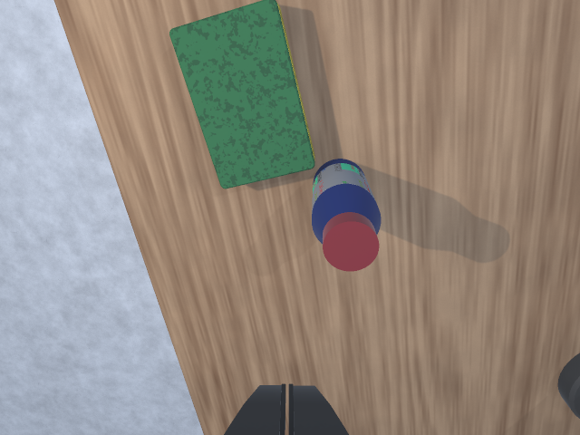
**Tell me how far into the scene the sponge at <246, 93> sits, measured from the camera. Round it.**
0.25 meters.

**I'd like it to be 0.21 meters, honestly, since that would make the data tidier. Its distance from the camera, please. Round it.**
0.25 meters.

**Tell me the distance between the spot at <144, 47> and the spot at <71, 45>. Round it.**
0.06 meters.

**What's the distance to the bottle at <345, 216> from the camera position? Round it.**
0.2 meters.

